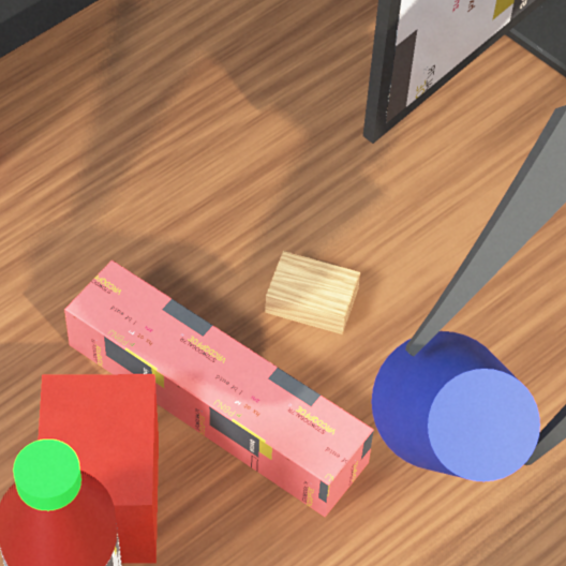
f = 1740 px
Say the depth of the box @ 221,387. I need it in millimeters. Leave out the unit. 972
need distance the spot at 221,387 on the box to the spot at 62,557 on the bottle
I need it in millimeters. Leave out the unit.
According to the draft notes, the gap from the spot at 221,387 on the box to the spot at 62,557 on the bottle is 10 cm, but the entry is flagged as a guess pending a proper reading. 186
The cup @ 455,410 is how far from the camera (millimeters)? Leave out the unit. 705
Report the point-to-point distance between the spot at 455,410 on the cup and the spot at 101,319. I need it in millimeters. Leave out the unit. 338
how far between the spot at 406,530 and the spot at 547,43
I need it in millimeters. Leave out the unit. 367
